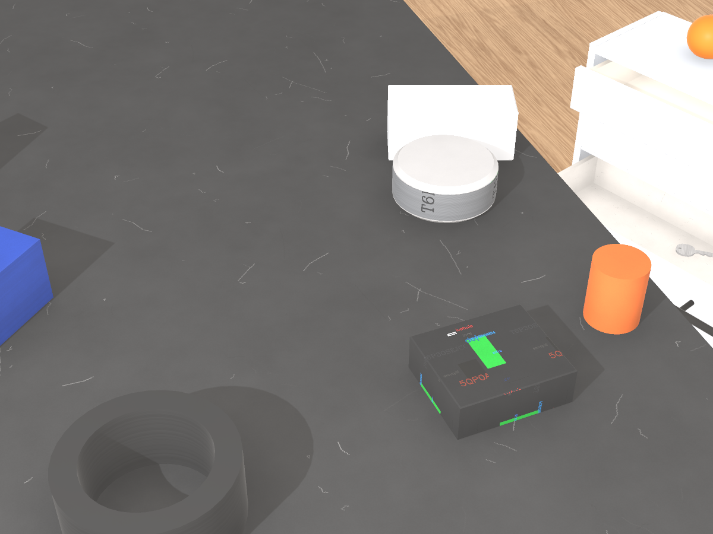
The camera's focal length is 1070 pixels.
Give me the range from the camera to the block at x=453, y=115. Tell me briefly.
Roughly 89.3cm.
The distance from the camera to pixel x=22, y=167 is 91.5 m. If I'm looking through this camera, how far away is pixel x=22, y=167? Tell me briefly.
That 91.5 m doesn't fit this picture. I'd estimate 91.5cm.
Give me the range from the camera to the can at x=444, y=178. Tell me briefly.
Roughly 83.6cm from the viewpoint.
